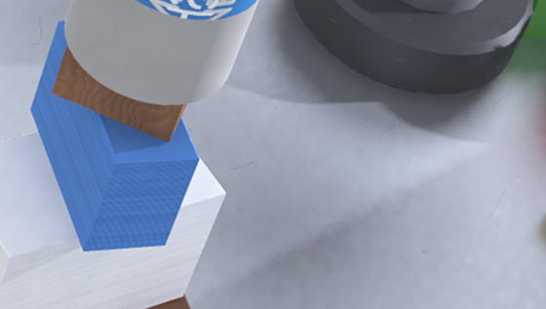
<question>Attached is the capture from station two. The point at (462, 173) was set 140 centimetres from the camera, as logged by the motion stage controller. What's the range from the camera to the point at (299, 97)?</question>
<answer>140.3 centimetres</answer>
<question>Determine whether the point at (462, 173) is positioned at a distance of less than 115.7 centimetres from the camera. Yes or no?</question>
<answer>no</answer>
